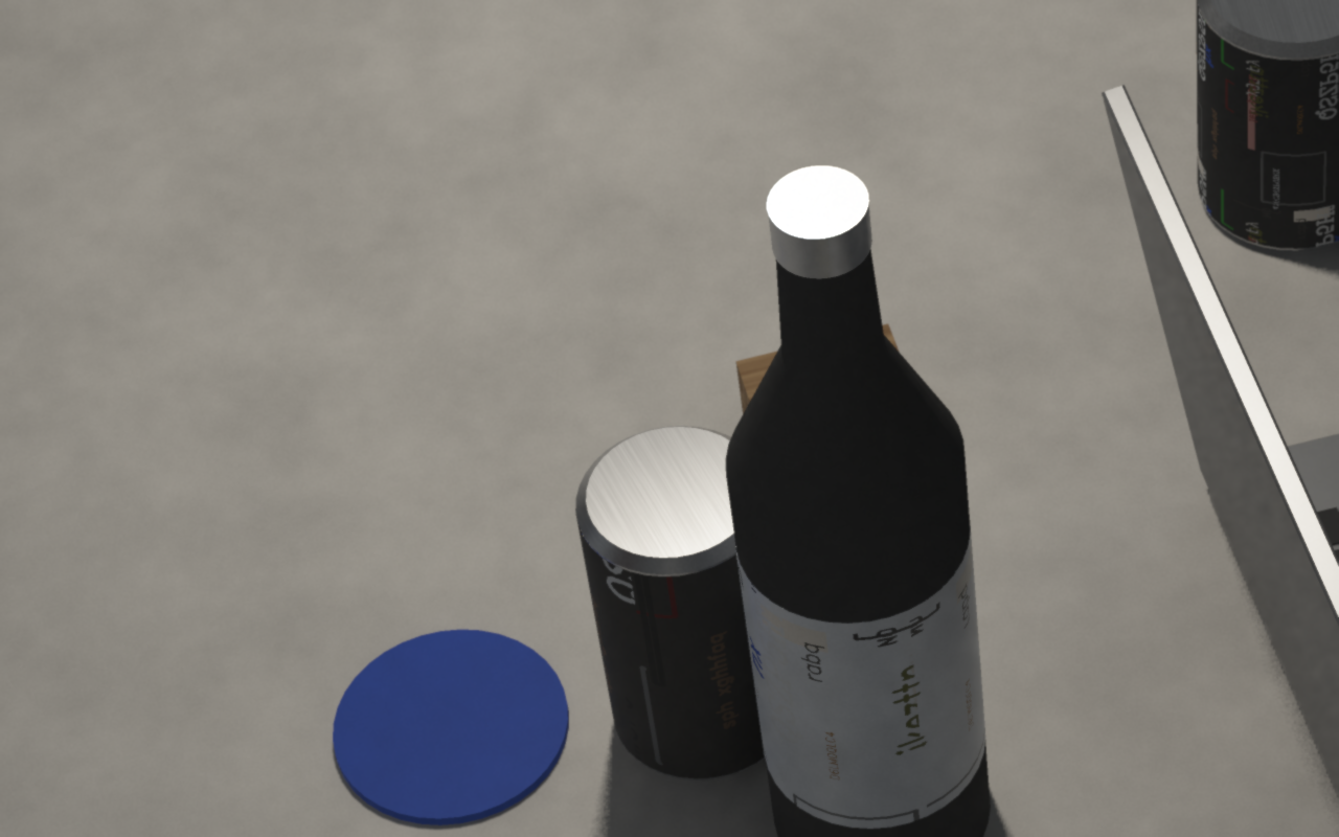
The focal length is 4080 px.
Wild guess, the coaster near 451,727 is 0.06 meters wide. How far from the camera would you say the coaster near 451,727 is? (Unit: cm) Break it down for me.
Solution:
True size ≈ 8.5 cm
Opposite edges: (335, 756), (565, 698)
Size in pixels = √((565 - 335)² + (756 - 698)²) = 237 px
Depth = focal length × true size / size in pixels = 4080 × 8.5 / 237 = 146.3 cm
